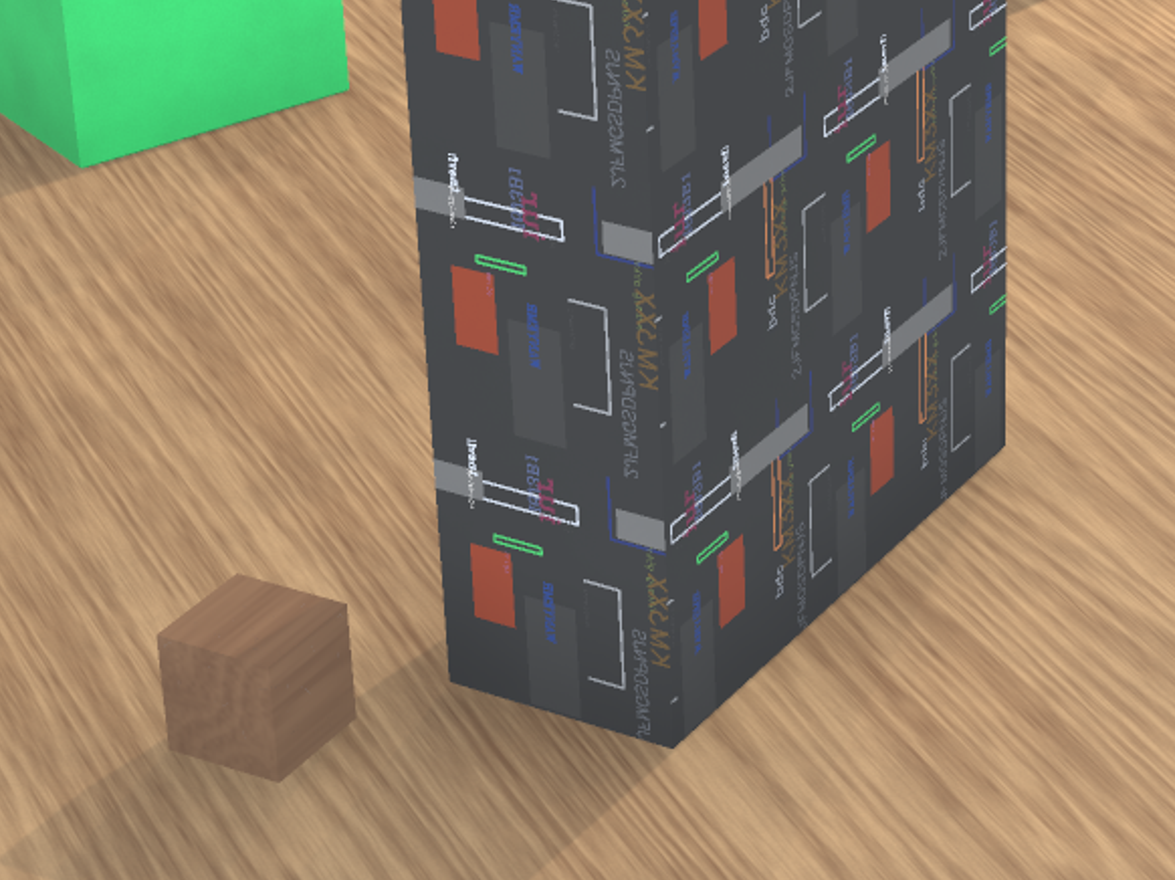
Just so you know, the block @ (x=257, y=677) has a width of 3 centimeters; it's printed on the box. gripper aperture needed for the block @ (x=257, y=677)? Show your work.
Real size ≈ 3.0 cm (given)
No estimate is needed, so the answer is 3.0 cm.
